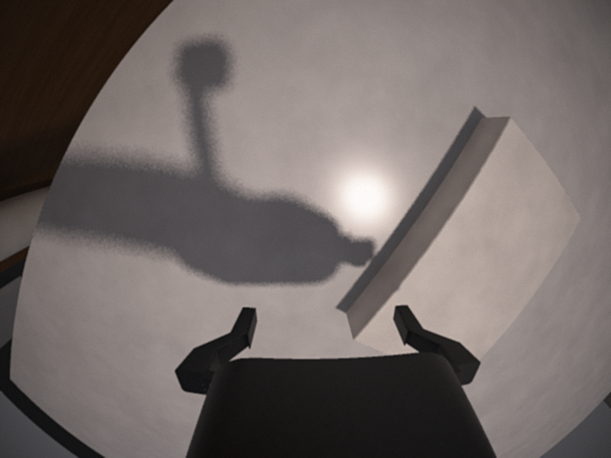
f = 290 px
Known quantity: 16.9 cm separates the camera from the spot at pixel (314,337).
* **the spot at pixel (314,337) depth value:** 16.9 cm
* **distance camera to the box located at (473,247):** 12.5 cm
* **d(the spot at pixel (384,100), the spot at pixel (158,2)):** 33 cm
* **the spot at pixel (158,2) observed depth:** 24.2 cm
